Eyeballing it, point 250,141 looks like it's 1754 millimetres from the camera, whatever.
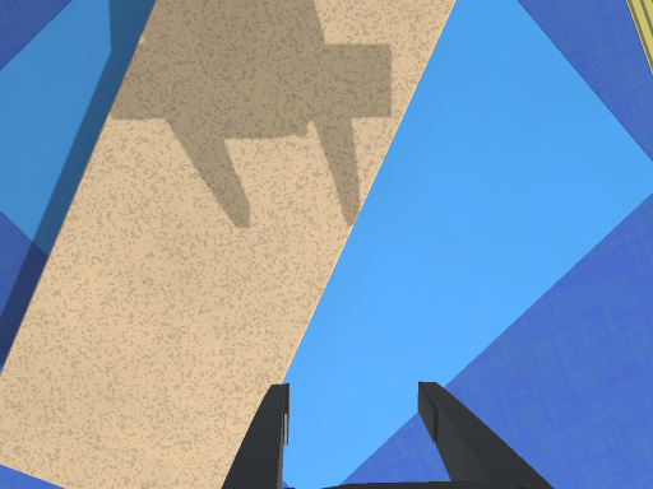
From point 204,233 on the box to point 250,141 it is 41 millimetres.
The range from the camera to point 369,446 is 310 millimetres.
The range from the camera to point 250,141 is 236 millimetres.
